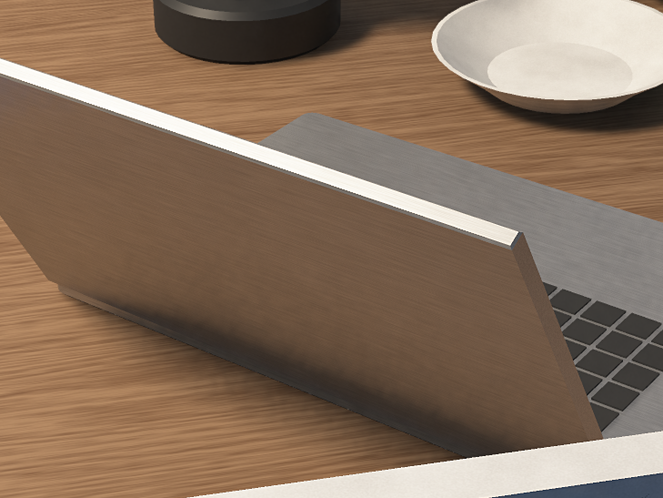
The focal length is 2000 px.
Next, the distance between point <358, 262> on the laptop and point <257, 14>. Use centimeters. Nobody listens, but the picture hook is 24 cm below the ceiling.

47.2 centimetres

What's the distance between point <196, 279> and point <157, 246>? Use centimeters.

2.3 centimetres

